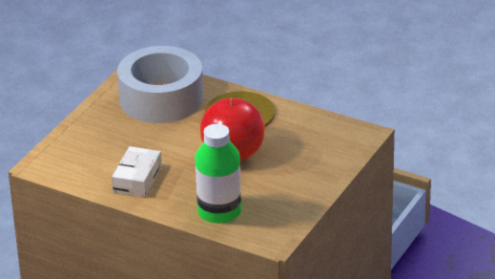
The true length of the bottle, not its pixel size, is 12 cm.
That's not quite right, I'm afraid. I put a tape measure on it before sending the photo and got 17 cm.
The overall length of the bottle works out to 17 cm.
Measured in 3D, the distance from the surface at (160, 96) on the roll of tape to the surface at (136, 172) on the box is 20 cm.
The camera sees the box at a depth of 338 cm.
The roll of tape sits 352 cm from the camera.
